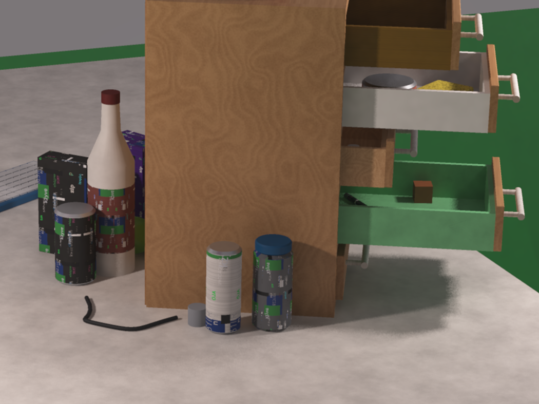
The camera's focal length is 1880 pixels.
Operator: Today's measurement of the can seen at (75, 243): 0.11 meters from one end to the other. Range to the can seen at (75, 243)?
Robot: about 2.47 meters
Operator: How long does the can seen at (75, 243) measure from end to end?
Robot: 0.11 meters
